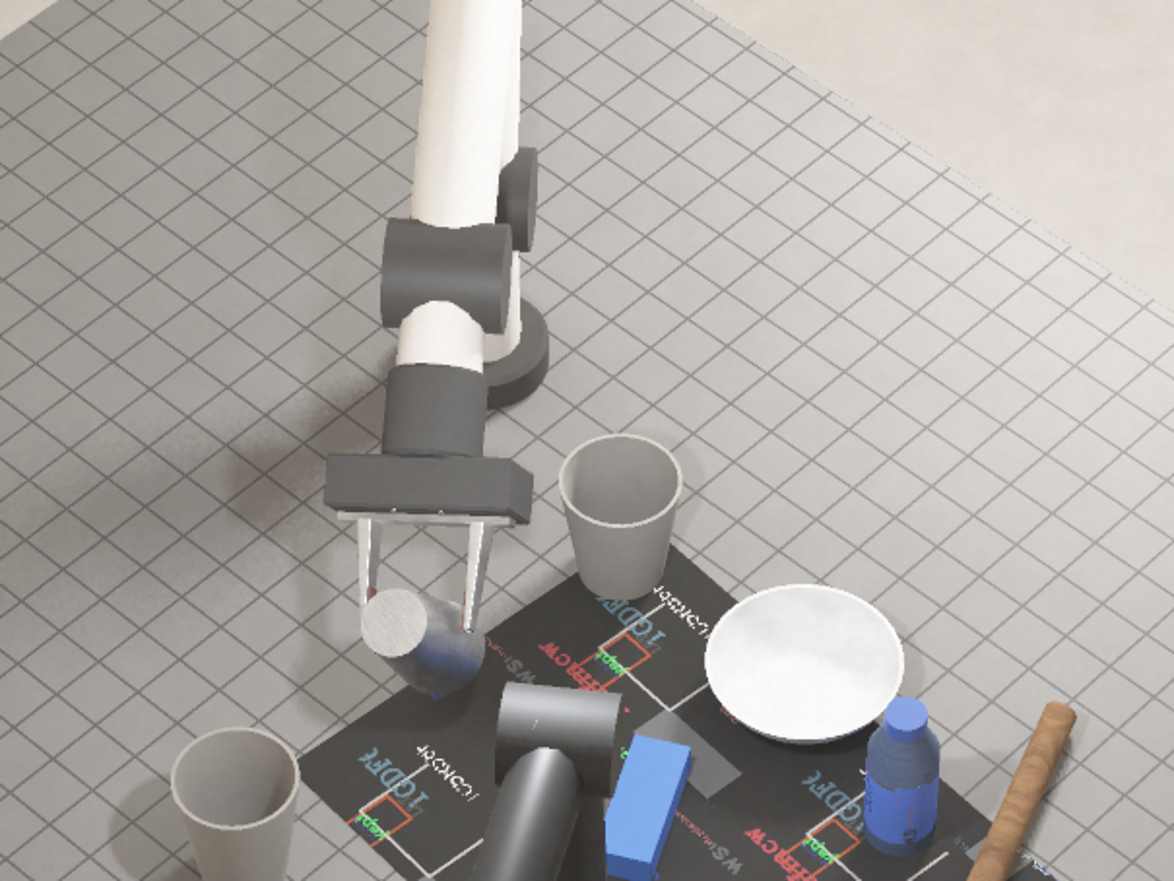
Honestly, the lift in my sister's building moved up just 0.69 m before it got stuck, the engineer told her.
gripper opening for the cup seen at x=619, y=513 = 0.08 m
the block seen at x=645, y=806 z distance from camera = 3.58 m
